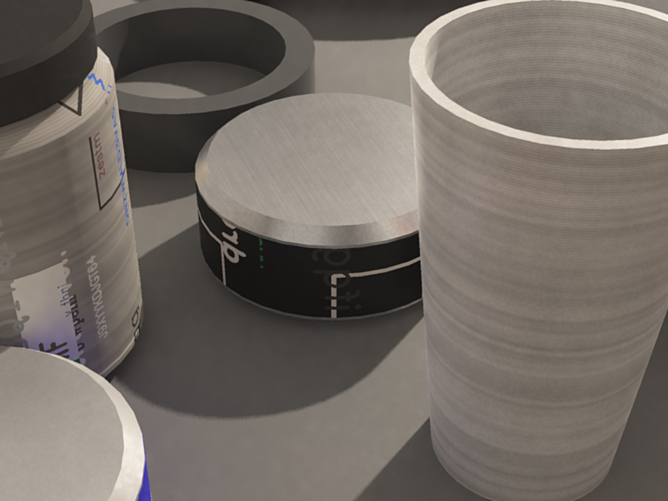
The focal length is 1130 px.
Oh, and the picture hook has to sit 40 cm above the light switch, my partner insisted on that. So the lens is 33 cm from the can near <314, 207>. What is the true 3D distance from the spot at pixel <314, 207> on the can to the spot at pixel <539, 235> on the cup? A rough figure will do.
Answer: Approximately 11 cm.
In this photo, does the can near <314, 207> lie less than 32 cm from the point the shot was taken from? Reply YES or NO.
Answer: NO.
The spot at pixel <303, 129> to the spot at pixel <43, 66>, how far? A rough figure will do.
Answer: Approximately 12 cm.
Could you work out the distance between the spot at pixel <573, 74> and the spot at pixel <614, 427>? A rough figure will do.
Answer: Approximately 9 cm.
